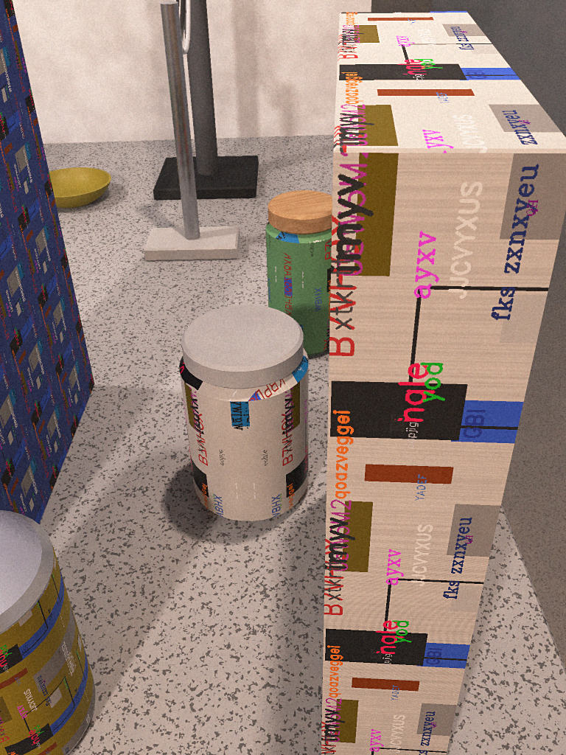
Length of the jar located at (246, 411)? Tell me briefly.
Looks like 134 millimetres.

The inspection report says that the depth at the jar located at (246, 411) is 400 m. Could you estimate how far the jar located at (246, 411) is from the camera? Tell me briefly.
It looks closer to 401 millimetres, so I'd double-check that 400 m.

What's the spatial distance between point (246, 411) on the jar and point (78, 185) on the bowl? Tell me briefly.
It comes to 640 millimetres.

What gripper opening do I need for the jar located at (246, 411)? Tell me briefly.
Somewhere near 73 millimetres.

